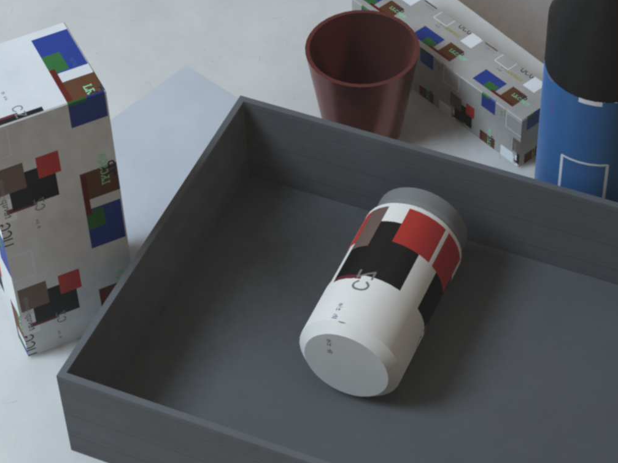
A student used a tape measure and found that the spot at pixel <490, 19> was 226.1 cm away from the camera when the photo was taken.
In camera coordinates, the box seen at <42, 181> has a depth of 135.7 cm.
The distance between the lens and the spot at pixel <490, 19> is 226.1 cm.
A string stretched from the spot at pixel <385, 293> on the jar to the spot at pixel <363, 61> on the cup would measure 29.5 cm.
